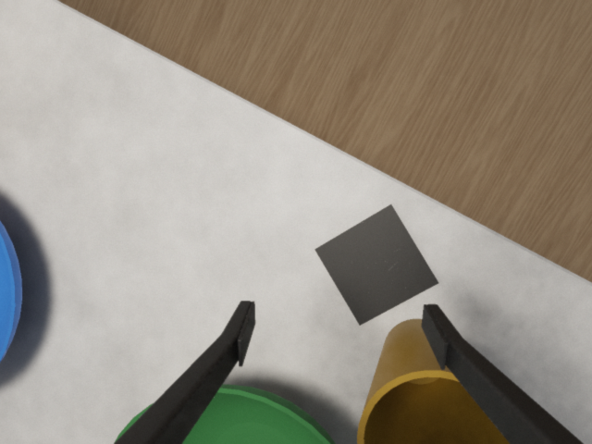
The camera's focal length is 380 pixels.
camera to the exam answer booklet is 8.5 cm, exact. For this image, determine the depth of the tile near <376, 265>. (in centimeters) 26.2 cm
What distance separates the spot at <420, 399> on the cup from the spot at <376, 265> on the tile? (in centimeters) 9.1 cm
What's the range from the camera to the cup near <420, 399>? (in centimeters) 24.3 cm
